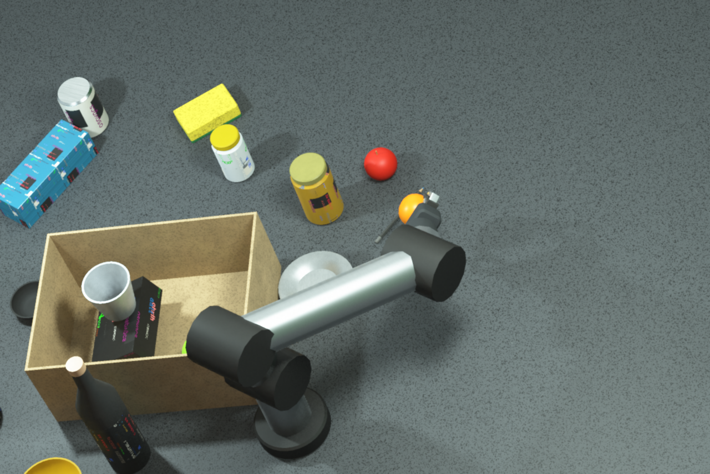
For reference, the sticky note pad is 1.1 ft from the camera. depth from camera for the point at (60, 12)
~15.7 ft
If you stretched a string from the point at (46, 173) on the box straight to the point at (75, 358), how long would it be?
~2.3 ft
